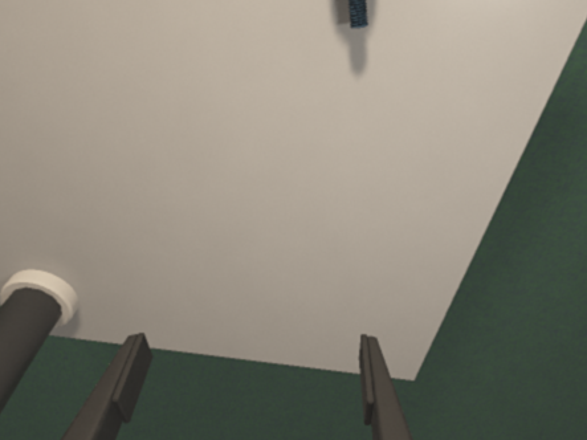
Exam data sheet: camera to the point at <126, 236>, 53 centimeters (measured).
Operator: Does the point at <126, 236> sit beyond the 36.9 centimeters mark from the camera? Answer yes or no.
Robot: Yes
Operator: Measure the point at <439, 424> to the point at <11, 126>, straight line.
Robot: I get 227.5 centimeters.
